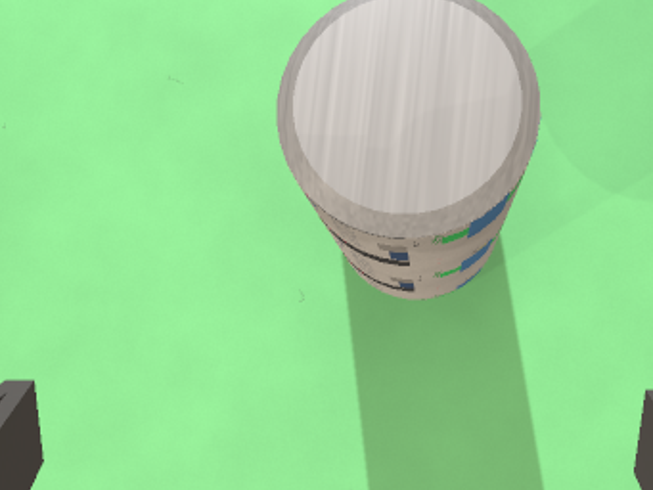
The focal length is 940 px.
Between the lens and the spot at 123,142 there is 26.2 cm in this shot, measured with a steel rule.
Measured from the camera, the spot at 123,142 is 26.2 cm away.
